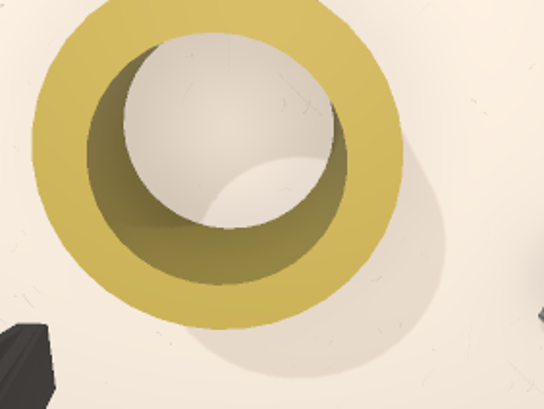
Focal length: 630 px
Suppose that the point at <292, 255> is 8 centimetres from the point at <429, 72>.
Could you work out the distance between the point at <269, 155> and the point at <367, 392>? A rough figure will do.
I get 11 centimetres.
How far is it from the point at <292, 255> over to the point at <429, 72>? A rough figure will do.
Straight line: 8 centimetres.
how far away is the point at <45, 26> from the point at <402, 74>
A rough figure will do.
12 centimetres
